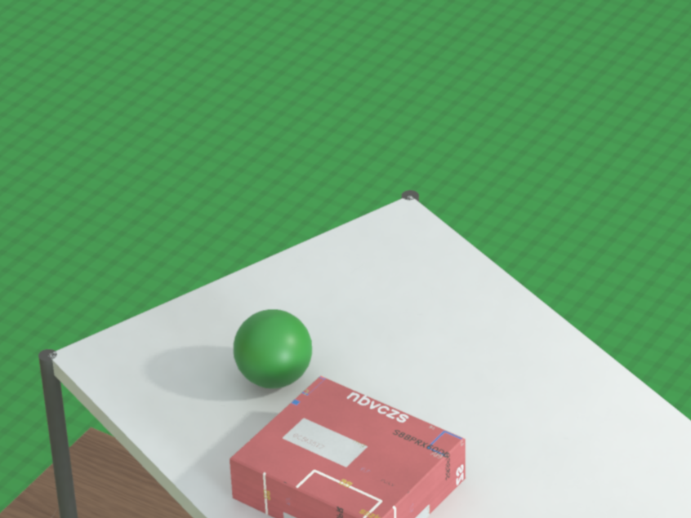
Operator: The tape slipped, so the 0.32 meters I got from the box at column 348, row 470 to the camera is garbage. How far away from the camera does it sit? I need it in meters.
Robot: 1.3 meters
